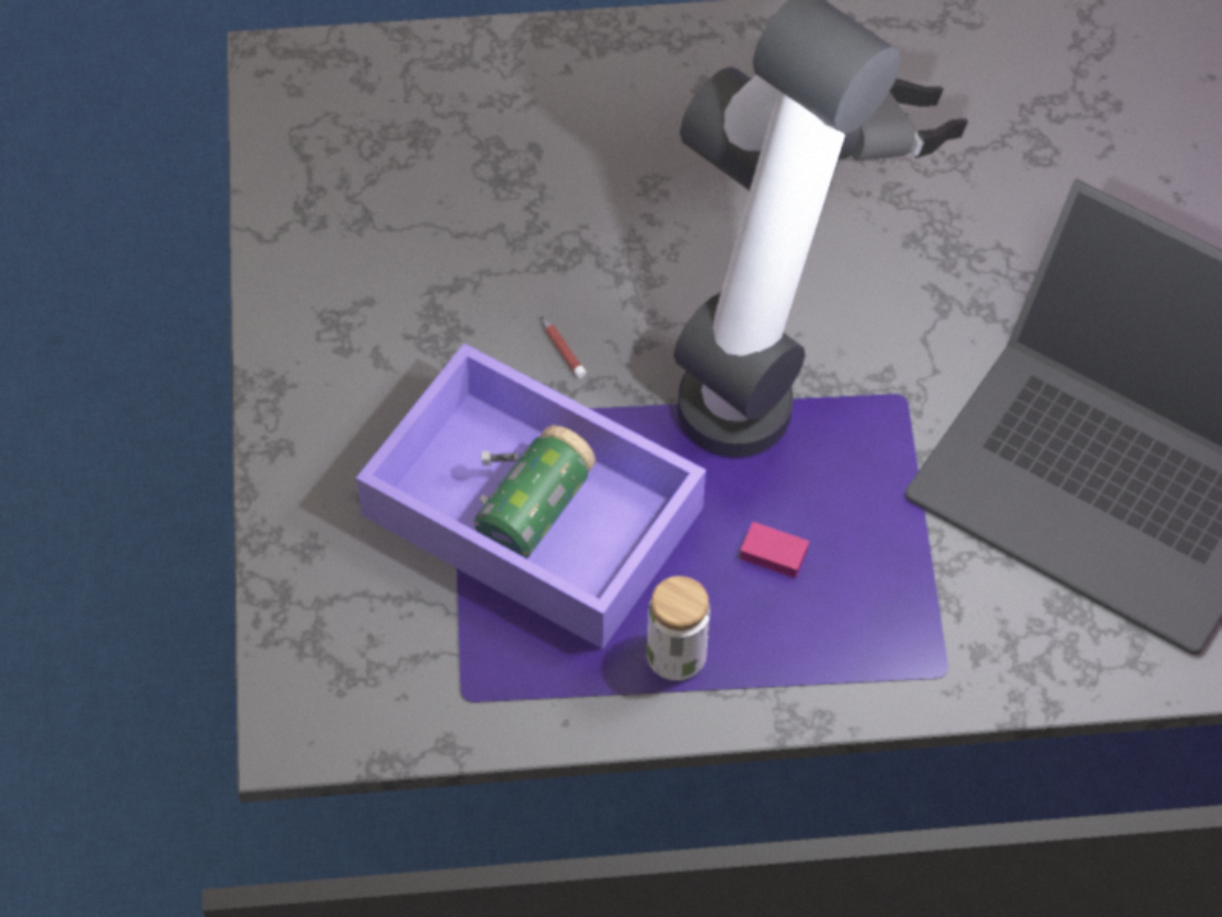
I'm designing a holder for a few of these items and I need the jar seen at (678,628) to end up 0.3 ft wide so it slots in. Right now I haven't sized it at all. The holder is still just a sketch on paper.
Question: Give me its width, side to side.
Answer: Measured across, the jar seen at (678,628) comes to 0.2 ft.

